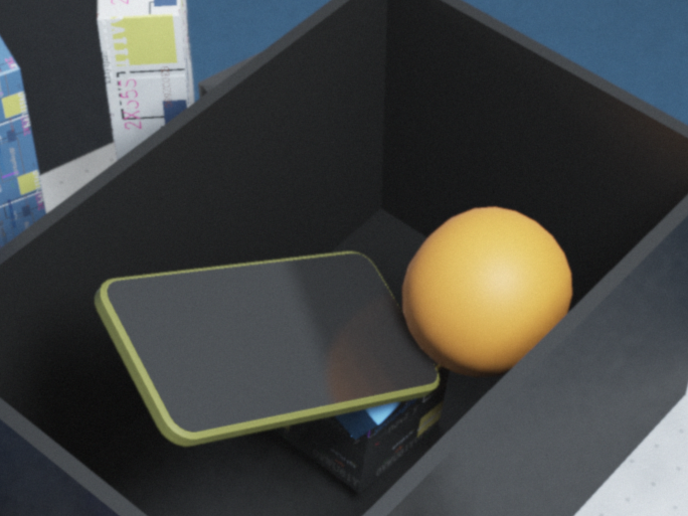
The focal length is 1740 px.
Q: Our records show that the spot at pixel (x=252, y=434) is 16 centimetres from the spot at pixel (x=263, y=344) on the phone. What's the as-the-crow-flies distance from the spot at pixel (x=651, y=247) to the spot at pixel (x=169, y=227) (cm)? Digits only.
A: 23.8
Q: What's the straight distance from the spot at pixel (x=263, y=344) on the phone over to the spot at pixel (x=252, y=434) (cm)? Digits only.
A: 16
